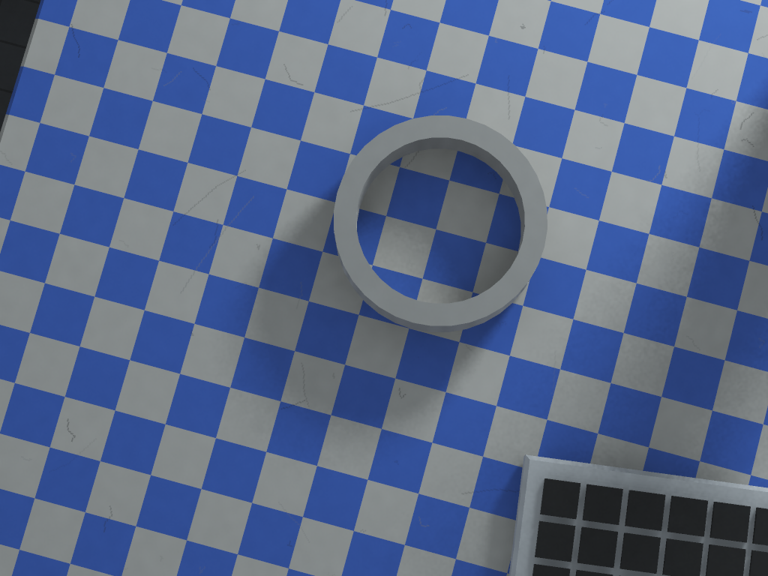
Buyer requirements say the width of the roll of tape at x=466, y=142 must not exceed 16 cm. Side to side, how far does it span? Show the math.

Distance from the camera ≈ 84.1 cm
Edges: (334, 223), (547, 223)
Size in pixels = 547 - 334 = 213 px
Focal length ≈ 1870 px
Actual size = distance from the camera × size in pixels / focal length = 84.1 × 213 / 1870 = 9.6 cm
